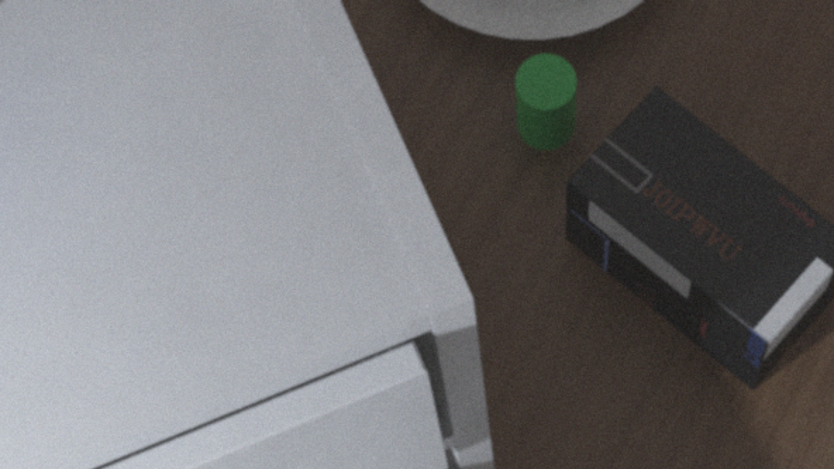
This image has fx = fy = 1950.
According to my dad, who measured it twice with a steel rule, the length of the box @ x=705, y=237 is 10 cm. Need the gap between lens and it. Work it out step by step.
Actual size = 10.0 cm (your figure)
Endpoints: (597, 148), (811, 322)
Size in the image = sqrt((811 - 597)**2 + (322 - 148)**2) = 276 px
Distance from the camera = focal length * actual size / size in the image = 1950 * 10.0 / 276 = 70.7 cm
